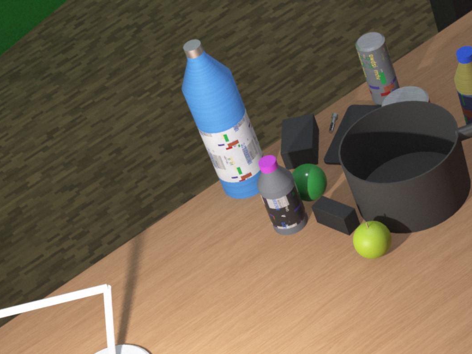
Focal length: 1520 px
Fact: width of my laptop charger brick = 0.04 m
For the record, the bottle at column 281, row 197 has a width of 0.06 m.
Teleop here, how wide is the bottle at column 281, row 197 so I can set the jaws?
No need to estimate: it's 0.06 m.
